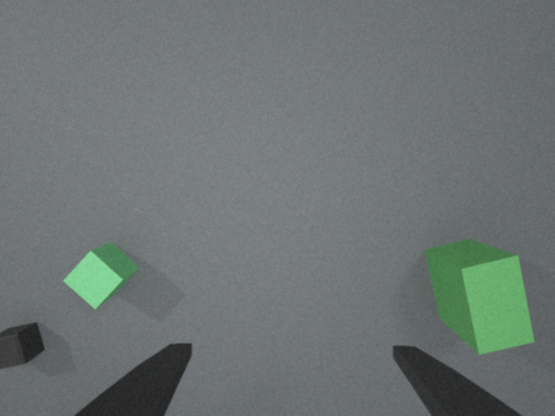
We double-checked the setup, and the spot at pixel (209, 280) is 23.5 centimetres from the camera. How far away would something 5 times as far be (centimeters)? 117.5
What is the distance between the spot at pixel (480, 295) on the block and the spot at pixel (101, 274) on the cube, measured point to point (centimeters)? 21.7
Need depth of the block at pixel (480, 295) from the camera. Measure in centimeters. 18.5
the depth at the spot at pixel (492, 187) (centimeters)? 22.6
